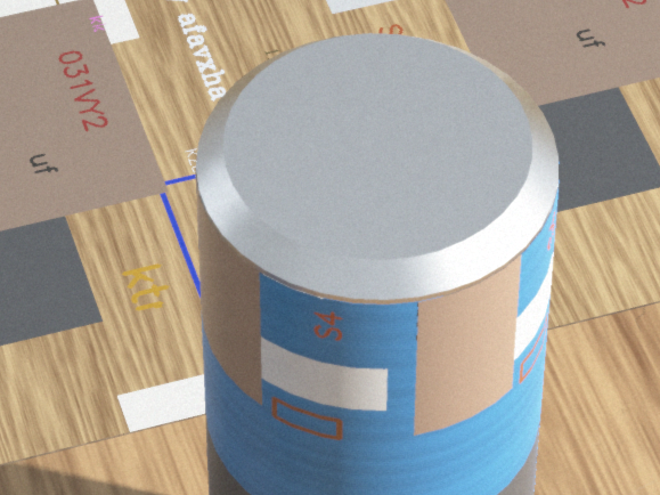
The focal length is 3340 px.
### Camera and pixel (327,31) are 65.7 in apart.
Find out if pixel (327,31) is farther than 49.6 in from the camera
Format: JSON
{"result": true}

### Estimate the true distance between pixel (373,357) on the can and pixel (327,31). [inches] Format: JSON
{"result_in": 47.1}

